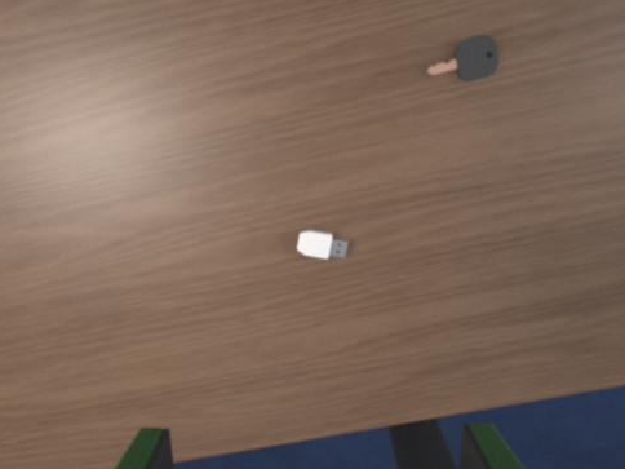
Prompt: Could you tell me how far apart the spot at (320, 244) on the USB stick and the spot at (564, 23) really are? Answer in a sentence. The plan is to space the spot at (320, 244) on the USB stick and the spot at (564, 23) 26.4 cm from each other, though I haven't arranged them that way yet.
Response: The segment joining the spot at (320, 244) on the USB stick and the spot at (564, 23) has a length of 20.9 cm.

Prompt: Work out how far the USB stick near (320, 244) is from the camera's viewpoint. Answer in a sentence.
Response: The USB stick near (320, 244) sits 31.2 cm from the camera.

